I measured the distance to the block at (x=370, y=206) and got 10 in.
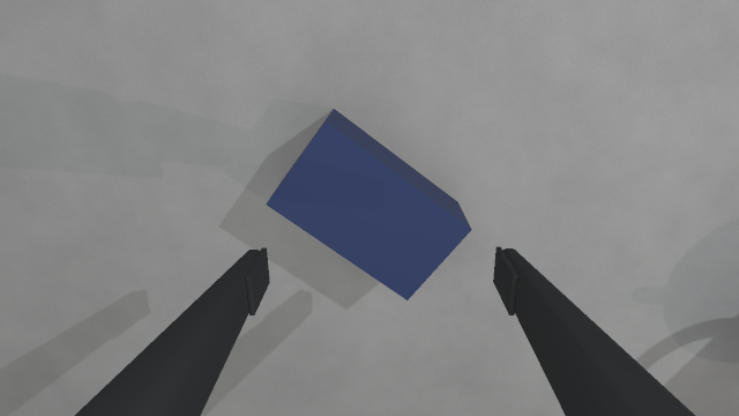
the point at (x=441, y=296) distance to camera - 13 in
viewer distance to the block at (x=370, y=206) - 10 in
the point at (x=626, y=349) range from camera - 13 in
